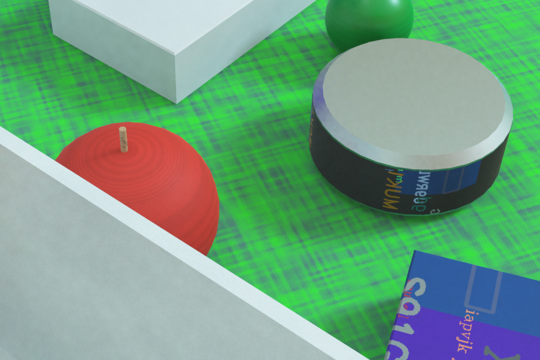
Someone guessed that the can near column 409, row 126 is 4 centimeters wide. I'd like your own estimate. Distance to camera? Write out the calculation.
Actual size ~ 8.2 cm
Endpoints: (311, 102), (504, 151)
Size in pixels = sqrt((504 - 311)**2 + (151 - 102)**2) = 199 px
Focal length ~ 1020 px
Distance from the camera = focal length * actual size / size in pixels = 1020 * 8.2 / 199 = 42.0 cm
